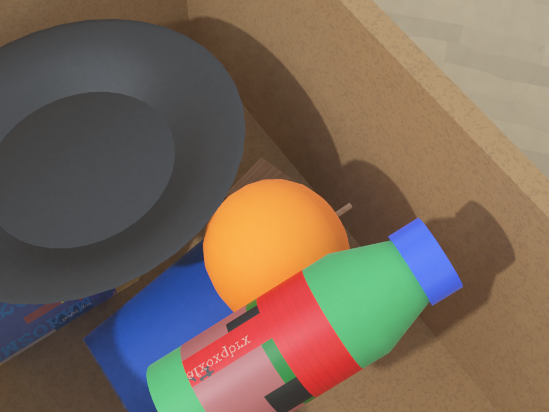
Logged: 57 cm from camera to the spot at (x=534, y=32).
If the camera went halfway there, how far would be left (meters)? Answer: 0.285 metres
